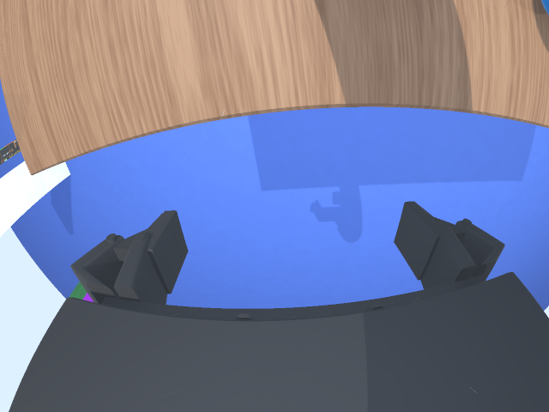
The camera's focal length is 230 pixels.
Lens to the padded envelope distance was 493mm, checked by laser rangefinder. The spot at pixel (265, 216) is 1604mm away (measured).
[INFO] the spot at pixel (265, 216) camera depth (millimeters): 1604
